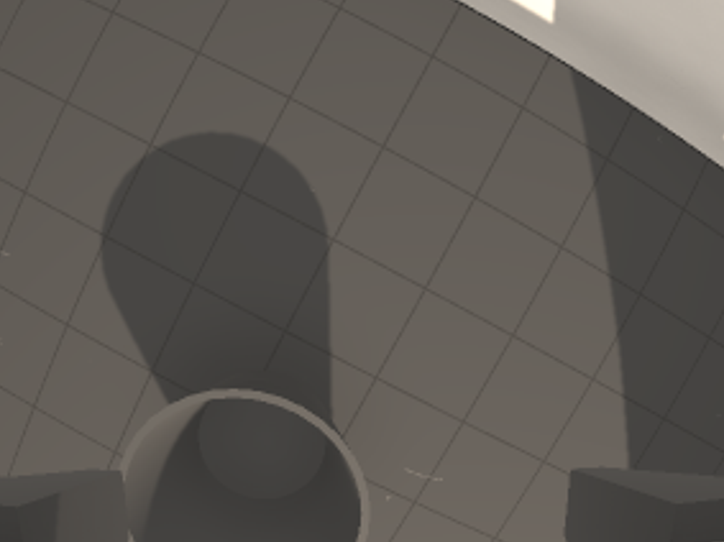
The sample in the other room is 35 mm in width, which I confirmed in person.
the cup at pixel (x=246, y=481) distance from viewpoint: 311 mm
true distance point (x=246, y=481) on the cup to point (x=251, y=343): 64 mm
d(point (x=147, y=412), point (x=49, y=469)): 61 mm
